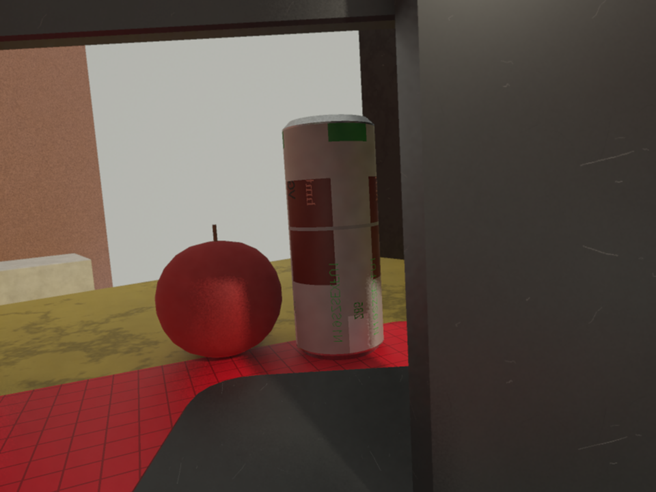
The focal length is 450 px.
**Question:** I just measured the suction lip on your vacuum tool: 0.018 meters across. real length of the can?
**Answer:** 0.131 meters

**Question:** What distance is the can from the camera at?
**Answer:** 0.24 meters

